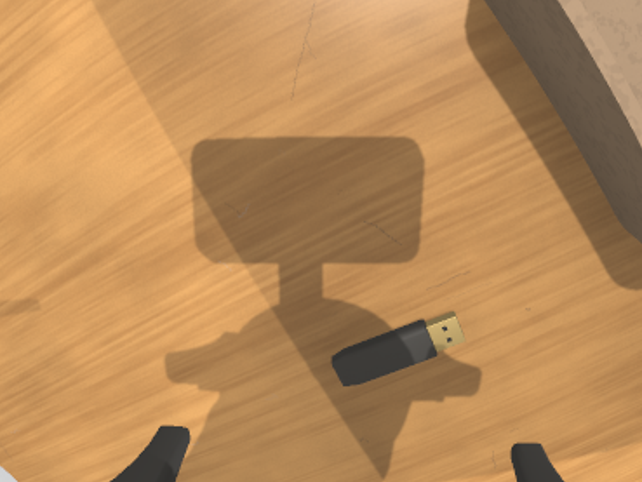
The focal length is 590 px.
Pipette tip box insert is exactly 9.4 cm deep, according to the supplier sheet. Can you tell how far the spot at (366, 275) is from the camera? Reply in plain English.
Estimated at 21.5 cm.
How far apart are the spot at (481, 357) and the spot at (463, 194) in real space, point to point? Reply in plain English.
About 6.9 cm.
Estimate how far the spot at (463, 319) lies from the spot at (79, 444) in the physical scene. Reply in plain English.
Around 18.6 cm.
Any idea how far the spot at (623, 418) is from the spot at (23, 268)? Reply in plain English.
Close to 26.9 cm.
